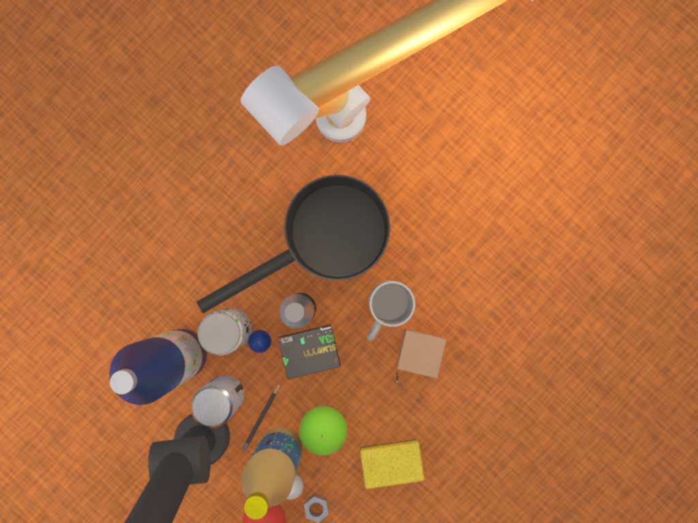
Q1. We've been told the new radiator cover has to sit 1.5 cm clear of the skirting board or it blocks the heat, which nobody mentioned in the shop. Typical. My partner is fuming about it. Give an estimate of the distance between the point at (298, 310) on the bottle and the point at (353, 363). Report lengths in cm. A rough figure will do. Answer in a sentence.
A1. It comes to 18 cm.

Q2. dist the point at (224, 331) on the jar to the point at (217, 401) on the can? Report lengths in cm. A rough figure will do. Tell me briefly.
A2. 11 cm or so.

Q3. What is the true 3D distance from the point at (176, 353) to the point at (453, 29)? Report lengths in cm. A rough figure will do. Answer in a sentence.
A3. That's roughly 61 cm.

